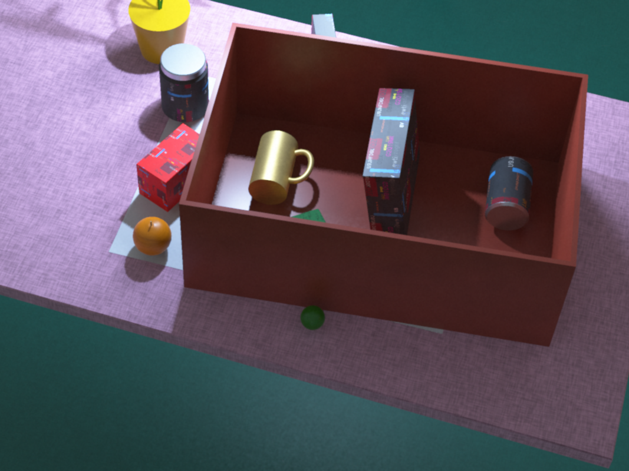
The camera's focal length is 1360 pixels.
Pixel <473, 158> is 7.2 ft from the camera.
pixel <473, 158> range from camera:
7.2 ft.
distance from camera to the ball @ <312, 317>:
6.4 ft.
